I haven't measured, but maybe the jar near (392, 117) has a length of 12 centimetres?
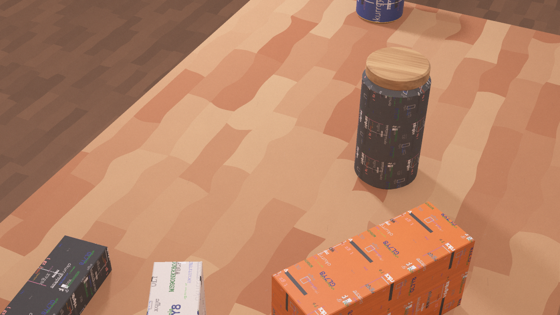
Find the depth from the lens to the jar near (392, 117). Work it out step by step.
True size ≈ 16.2 cm
Edges: (385, 189), (399, 47)
Size in the image = √((399 - 385)² + (189 - 47)²) = 143 px
Focal length ≈ 770 px
Depth = focal length · true size / size in the image = 770 · 16.2 / 143 = 87.2 cm
